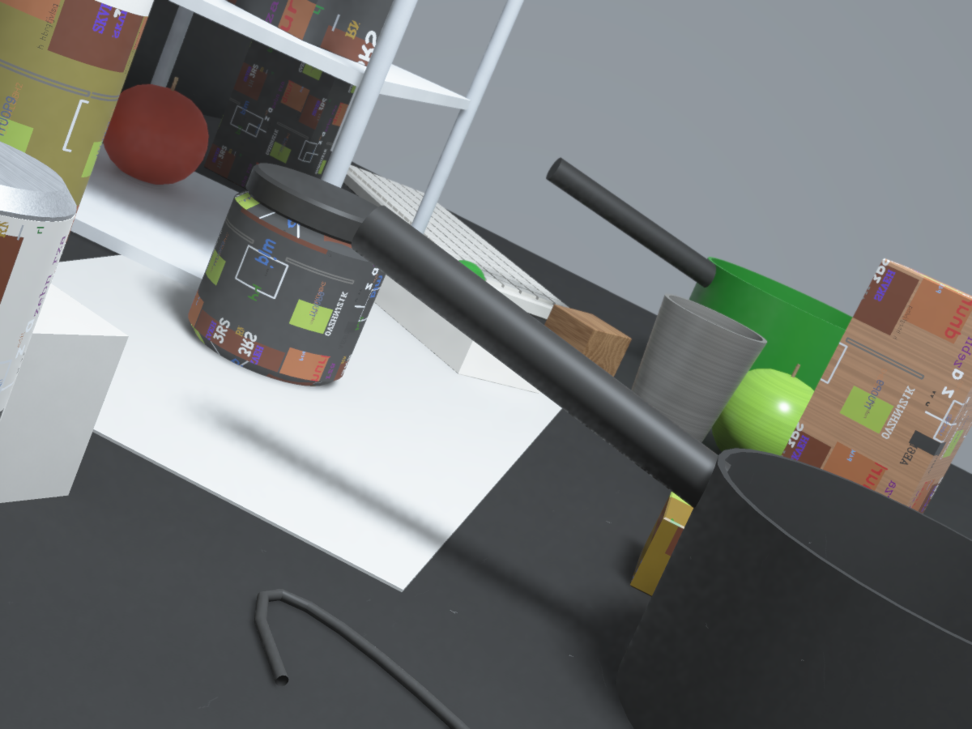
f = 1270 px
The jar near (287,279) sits 64.2cm from the camera.
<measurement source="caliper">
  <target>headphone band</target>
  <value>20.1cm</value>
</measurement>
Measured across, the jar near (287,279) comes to 8.7cm.
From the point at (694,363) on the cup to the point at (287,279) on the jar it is 30cm.
